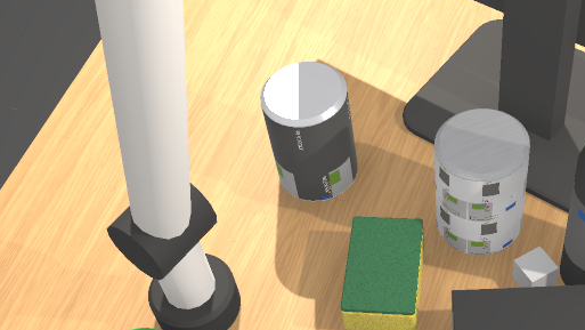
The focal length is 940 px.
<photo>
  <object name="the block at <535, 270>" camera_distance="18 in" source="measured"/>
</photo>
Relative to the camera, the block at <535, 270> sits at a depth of 18 in.
